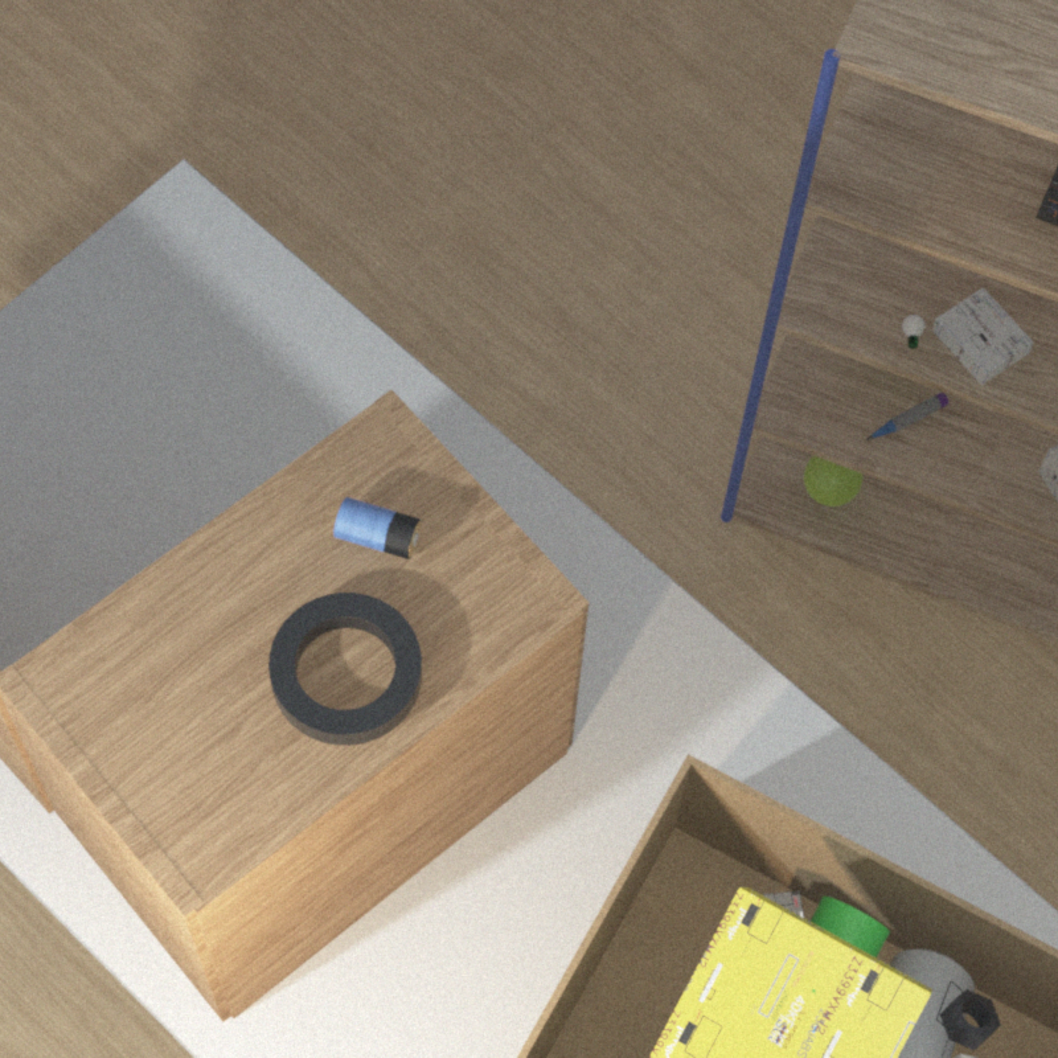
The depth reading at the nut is 198 cm.
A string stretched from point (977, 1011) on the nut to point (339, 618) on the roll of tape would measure 61 cm.
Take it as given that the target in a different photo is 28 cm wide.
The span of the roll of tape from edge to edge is 11 cm.
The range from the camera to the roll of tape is 188 cm.
